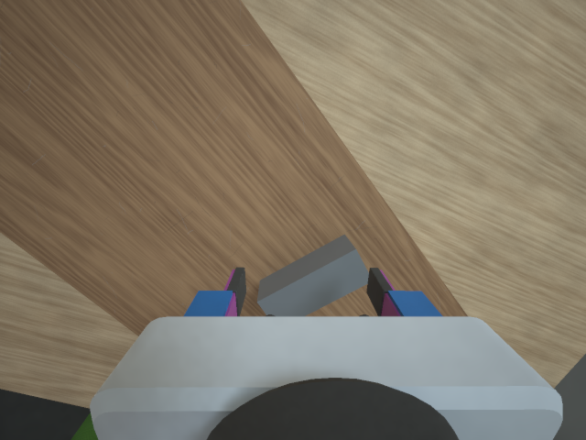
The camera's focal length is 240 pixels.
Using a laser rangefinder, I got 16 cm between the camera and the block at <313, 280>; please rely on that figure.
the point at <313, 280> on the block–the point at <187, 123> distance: 13 cm
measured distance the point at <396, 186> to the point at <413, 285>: 9 cm
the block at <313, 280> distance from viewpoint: 16 cm
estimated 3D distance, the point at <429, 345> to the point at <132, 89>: 19 cm
